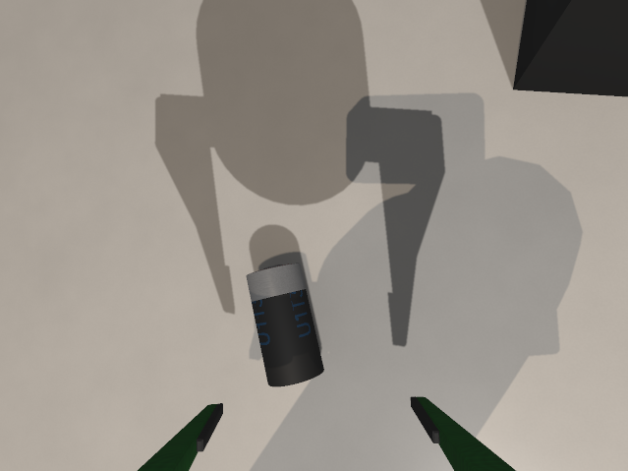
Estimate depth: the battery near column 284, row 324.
15.2 cm

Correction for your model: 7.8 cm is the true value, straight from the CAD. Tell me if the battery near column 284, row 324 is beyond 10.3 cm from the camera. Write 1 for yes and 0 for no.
0

